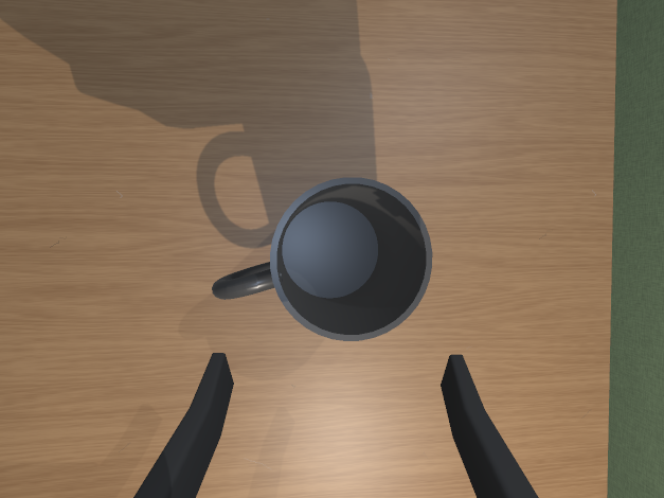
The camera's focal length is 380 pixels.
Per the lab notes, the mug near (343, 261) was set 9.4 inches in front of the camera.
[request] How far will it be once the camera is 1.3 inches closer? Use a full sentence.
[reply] That would be 8.1 inches.
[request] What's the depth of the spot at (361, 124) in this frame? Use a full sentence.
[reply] Along the camera's viewing axis, the spot at (361, 124) is 9.4 inches out.
